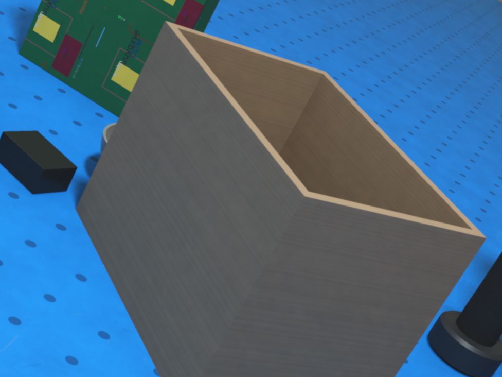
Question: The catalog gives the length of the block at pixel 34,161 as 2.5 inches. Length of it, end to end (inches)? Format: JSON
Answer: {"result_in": 2.5}

